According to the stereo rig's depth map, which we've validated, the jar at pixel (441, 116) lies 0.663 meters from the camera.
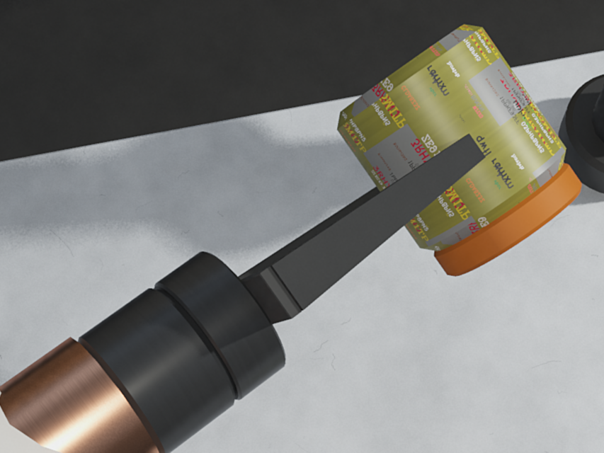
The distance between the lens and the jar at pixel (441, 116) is 0.663 meters.
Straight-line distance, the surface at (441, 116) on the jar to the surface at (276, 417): 0.334 meters.
